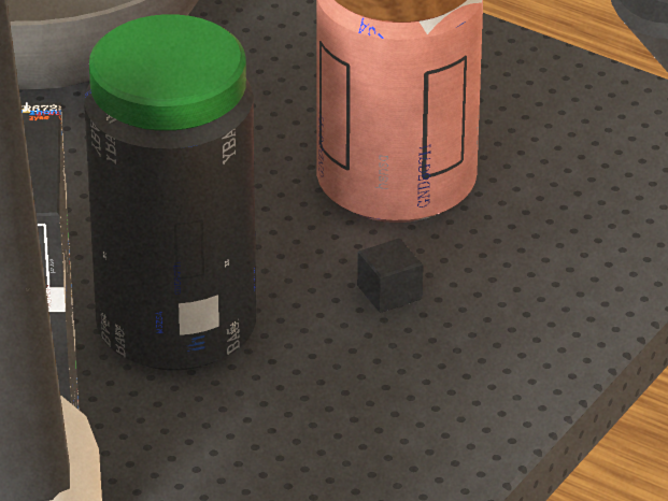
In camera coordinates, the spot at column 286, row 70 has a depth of 1.6m.
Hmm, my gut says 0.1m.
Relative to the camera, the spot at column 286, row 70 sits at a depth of 1.6m.
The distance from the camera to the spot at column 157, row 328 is 1.4m.
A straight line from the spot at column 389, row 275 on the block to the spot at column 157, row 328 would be 0.1m long.
